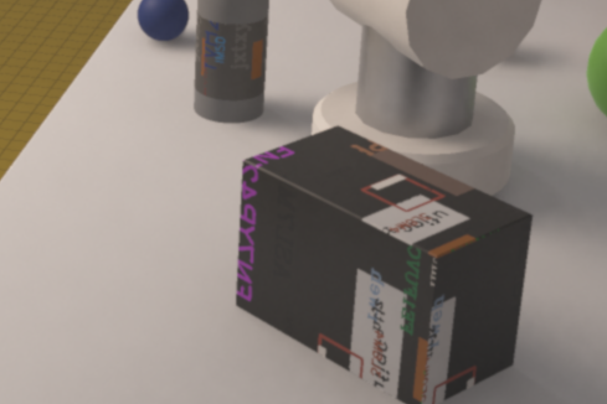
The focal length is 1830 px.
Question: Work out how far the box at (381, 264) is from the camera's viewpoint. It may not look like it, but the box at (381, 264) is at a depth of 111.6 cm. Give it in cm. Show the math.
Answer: Distance ~ 111.6 cm (as stated)
No estimate is needed, so the answer is 111.6 cm.
